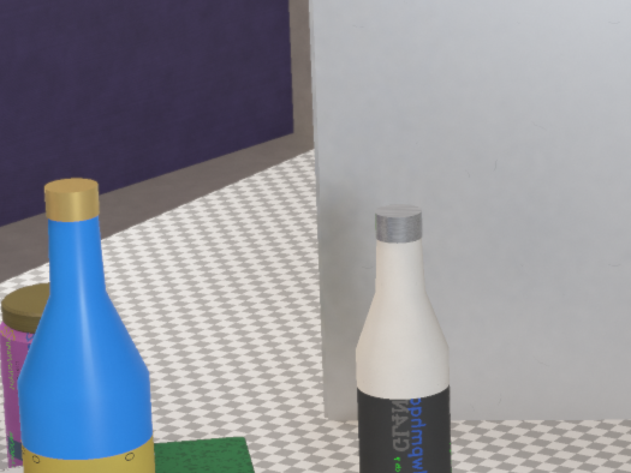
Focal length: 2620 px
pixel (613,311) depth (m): 1.91
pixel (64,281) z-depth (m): 1.48
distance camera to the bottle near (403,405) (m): 1.66
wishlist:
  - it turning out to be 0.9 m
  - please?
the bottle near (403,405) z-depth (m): 1.66
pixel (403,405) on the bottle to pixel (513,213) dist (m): 0.28
